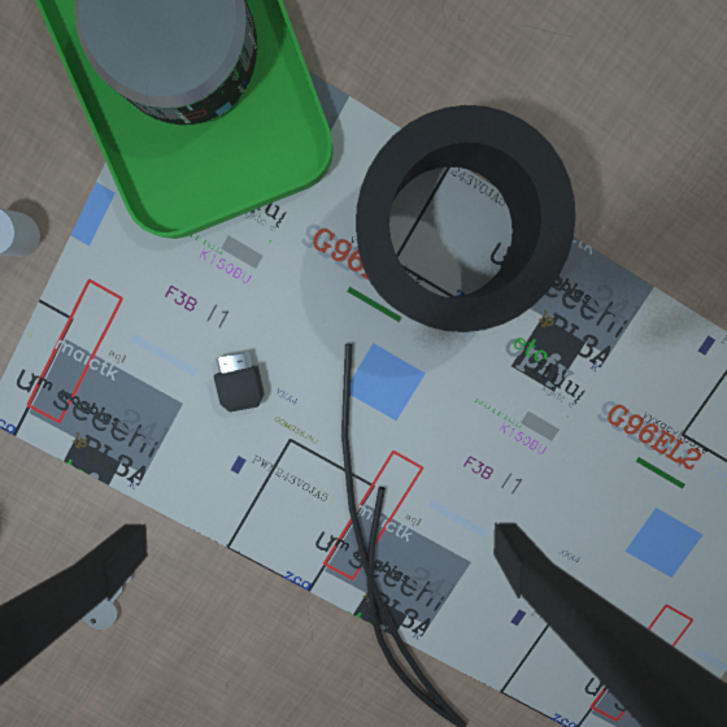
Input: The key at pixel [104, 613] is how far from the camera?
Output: 32.3 centimeters.
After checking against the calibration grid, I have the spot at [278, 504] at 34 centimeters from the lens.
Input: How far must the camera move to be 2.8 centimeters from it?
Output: 31.2 centimeters.
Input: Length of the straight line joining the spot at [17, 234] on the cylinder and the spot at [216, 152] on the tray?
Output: 12.9 centimeters.
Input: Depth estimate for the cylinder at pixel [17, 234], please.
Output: 29.3 centimeters.
